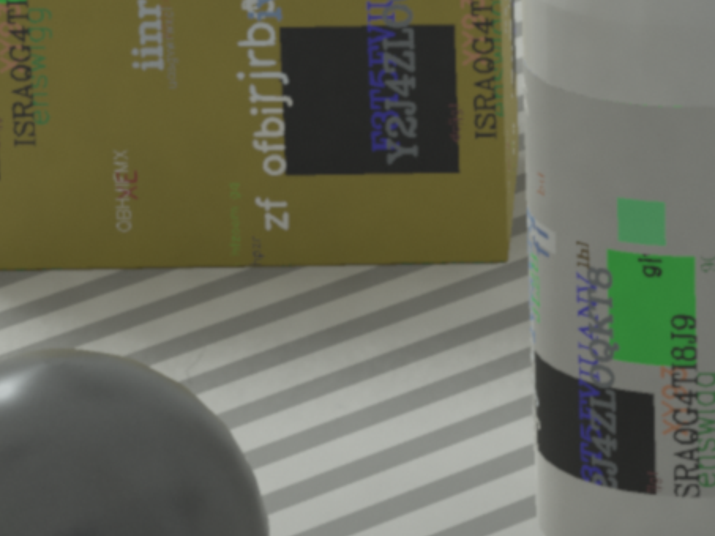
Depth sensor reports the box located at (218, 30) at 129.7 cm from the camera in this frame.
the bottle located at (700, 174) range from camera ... 113.5 cm
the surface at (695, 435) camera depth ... 115.1 cm
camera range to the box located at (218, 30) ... 129.7 cm
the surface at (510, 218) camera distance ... 132.3 cm
